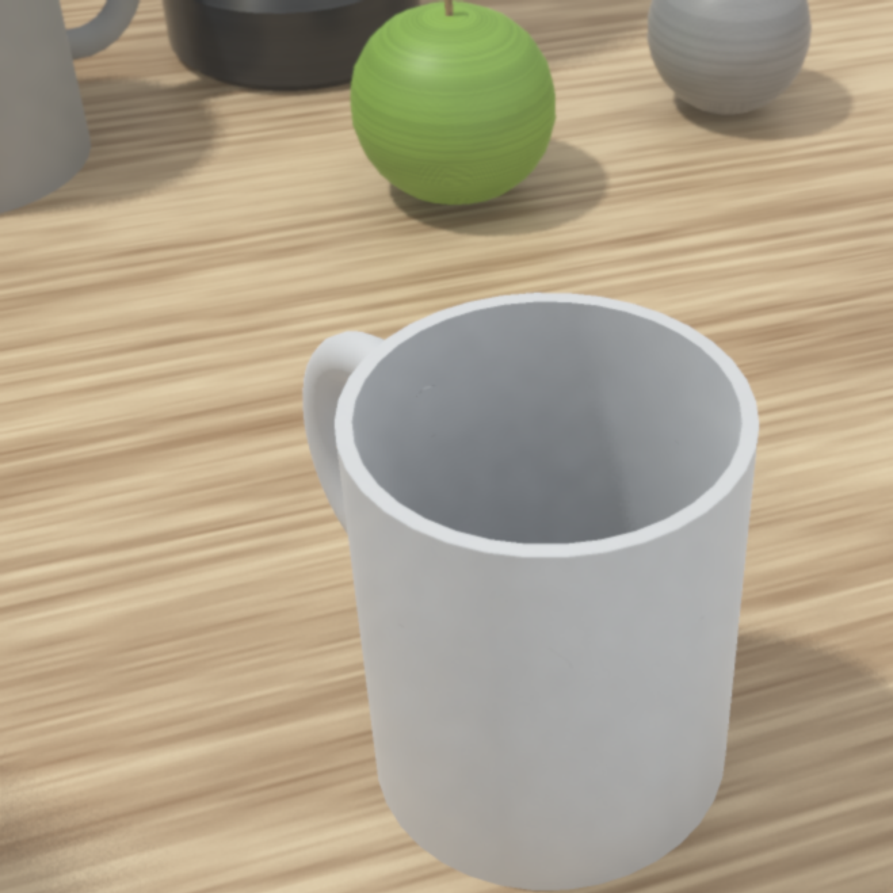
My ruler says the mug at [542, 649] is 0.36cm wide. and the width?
I think there's been a mix-up: it looks like 7.3cm, not 0.36cm.
